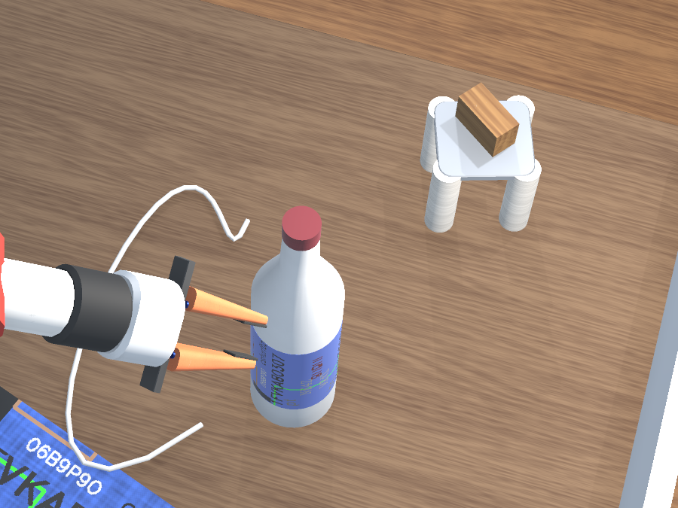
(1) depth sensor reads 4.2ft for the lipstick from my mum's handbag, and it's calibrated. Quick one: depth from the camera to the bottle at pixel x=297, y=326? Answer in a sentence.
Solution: Its depth is about 4.9ft.
